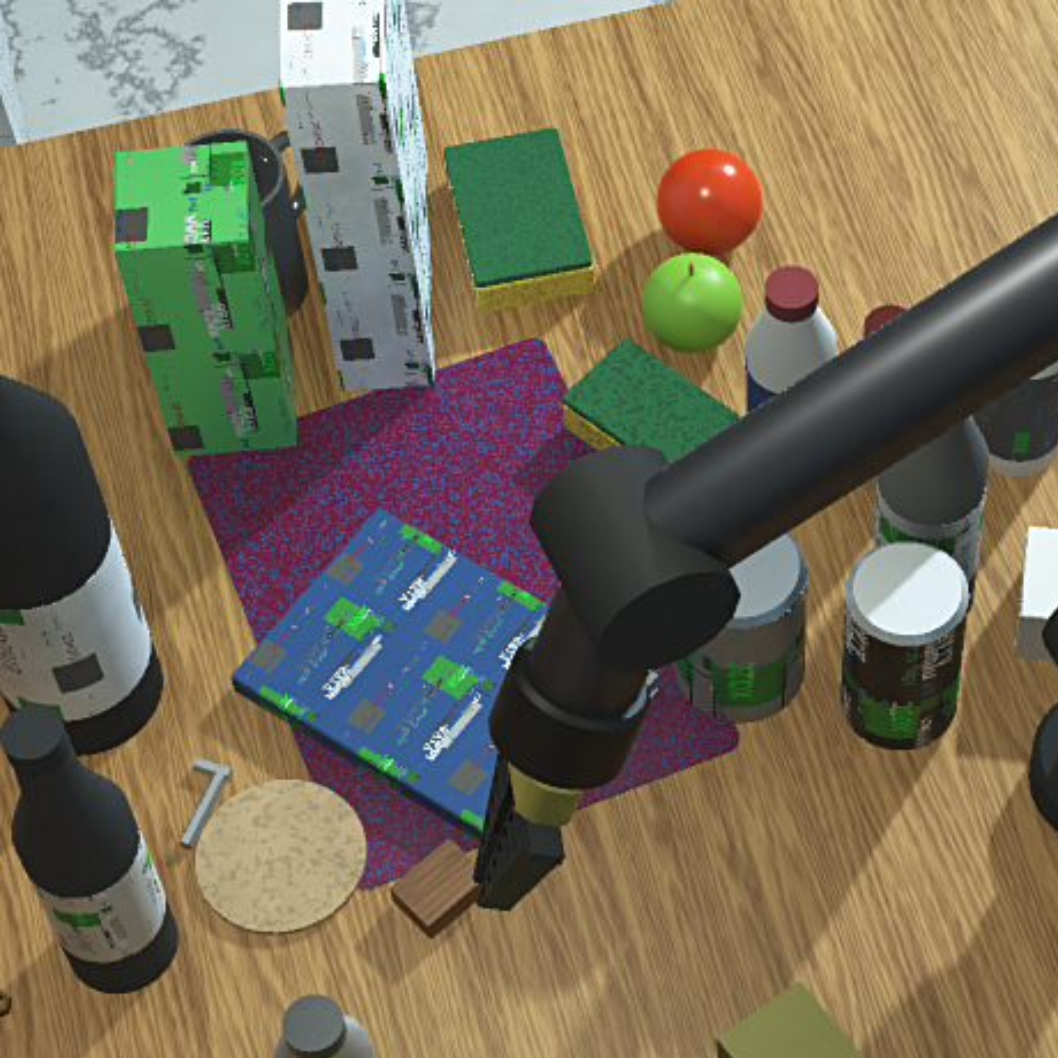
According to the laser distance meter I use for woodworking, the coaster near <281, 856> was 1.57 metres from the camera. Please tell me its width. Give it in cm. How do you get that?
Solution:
Distance from the camera ~ 157.0 cm (from the question)
Opposite edges: (196, 857), (364, 857)
Apparent size = 364 - 196 = 168 px
Focal length ~ 2850 px
Physical size = distance from the camera * apparent size / focal length = 157.0 * 168 / 2850 = 9.3 cm
